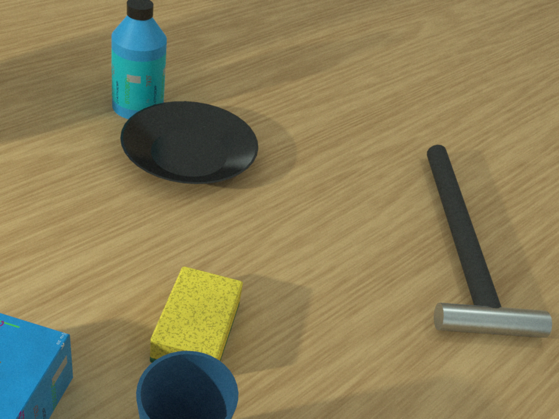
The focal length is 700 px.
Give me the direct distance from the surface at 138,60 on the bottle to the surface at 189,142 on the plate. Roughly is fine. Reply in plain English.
That's roughly 11 centimeters.
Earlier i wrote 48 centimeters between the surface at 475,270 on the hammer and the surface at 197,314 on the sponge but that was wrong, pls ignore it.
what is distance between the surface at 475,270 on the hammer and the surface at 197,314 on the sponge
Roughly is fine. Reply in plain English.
~30 centimeters
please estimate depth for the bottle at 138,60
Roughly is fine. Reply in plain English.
Depth: 80 centimeters.
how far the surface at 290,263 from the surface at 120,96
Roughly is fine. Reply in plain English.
Somewhere around 31 centimeters.
